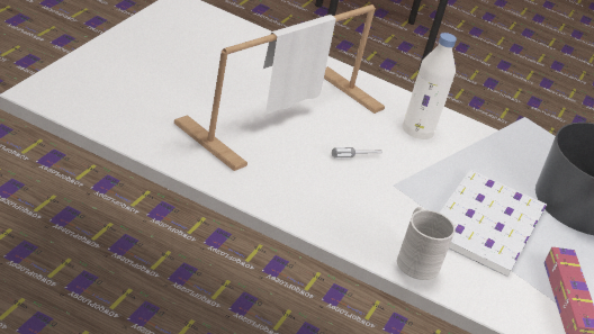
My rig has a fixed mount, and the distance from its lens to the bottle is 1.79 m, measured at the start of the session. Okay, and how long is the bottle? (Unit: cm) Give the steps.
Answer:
Distance from the camera = 179.0 cm (as stated)
Opposite edges: (415, 137), (449, 34)
Span in pixels = √((449 - 415)² + (137 - 34)²) = 108 px
Focal length ≈ 960 px
Actual span = distance from the camera × span in pixels / focal length = 179.0 × 108 / 960 = 20.1 cm
